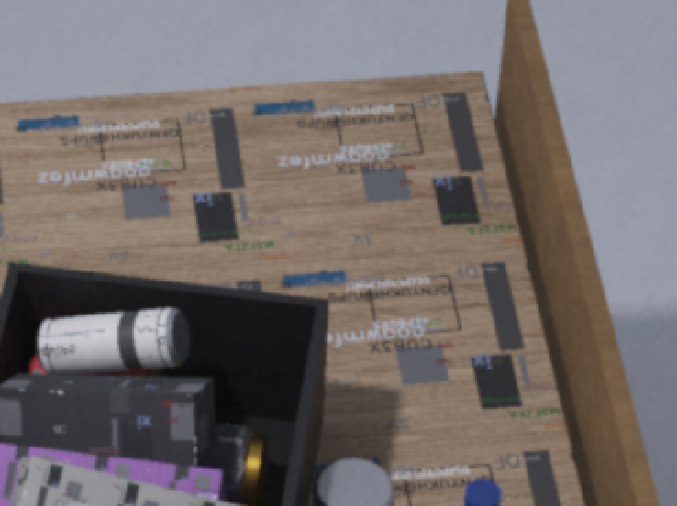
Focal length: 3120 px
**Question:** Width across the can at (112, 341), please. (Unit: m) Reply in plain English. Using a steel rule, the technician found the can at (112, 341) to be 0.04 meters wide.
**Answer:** No need to estimate: it's 0.04 meters.

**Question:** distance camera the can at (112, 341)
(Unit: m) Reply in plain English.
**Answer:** The depth is 2.19 meters.

